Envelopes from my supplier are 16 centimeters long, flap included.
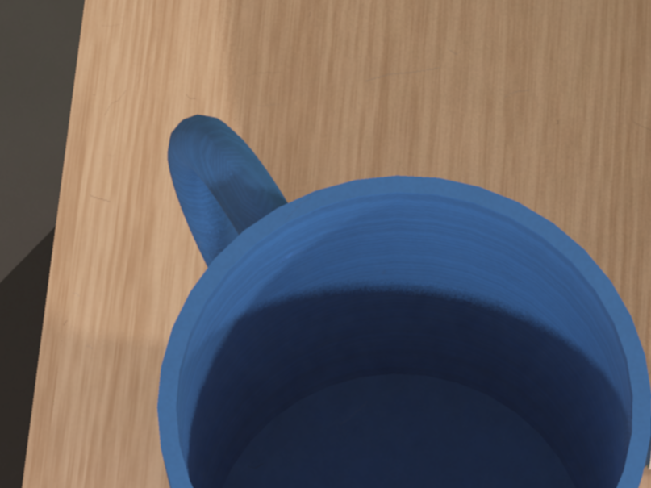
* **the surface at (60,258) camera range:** 52.8 centimeters
